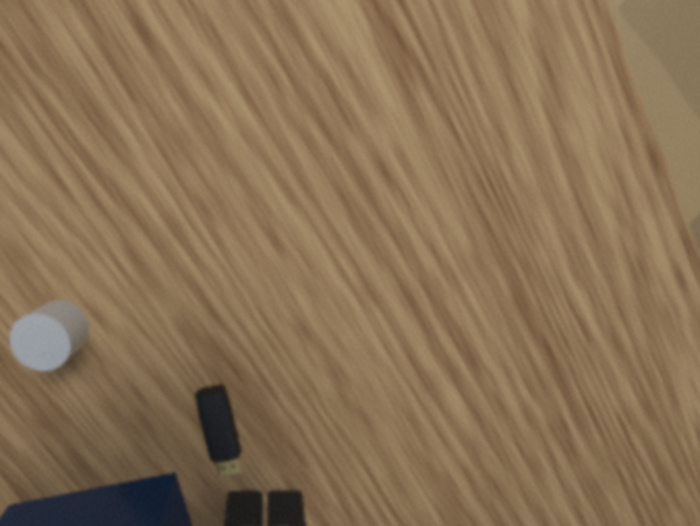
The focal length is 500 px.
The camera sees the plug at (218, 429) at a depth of 15.1 cm.
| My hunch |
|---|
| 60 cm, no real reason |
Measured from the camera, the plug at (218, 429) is 15.1 cm away.
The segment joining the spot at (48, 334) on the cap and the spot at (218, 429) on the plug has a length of 5.9 cm.
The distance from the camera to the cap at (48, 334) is 13 cm.
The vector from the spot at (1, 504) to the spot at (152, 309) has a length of 9.3 cm.
